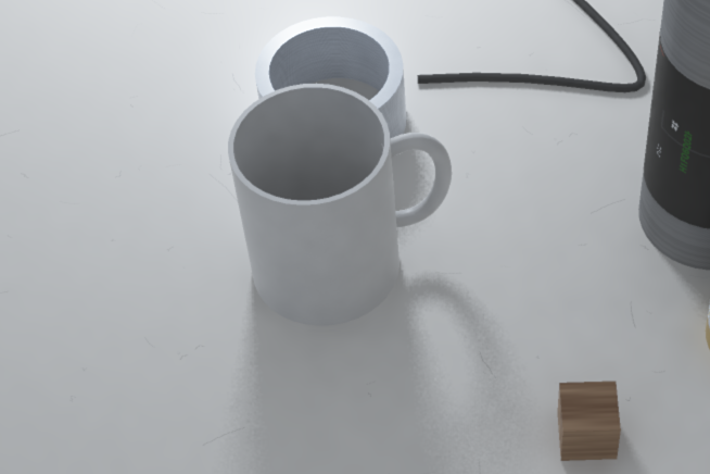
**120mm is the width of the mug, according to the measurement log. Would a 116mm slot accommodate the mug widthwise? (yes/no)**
no

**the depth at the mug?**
The camera is separated from the mug by 902mm.

